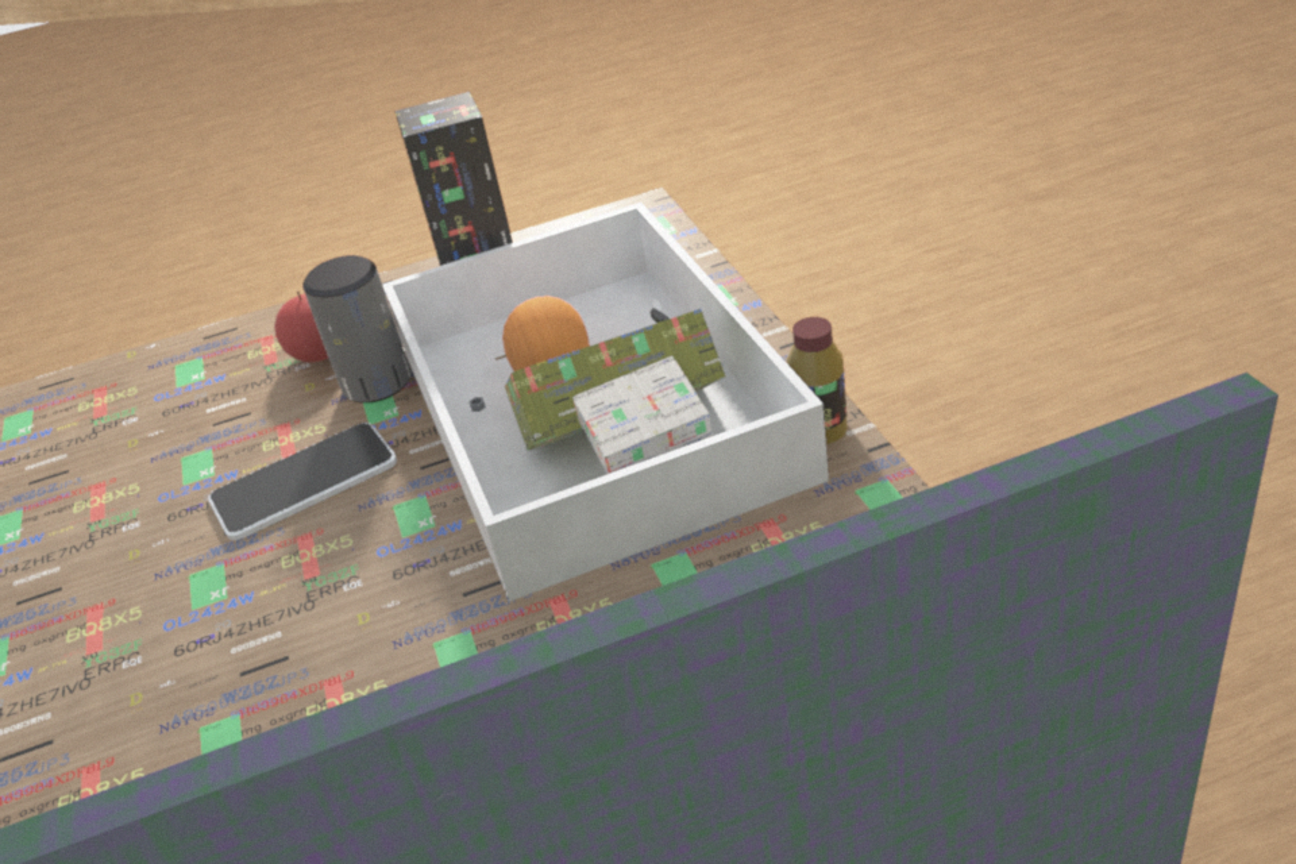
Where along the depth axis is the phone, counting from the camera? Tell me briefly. Close to 1028mm.
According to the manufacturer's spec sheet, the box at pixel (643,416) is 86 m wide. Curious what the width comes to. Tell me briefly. That 86 m doesn't fit this picture. I'd estimate 86mm.
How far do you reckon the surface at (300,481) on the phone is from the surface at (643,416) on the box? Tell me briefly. It's about 318mm.
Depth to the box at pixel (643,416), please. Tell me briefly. About 906mm.
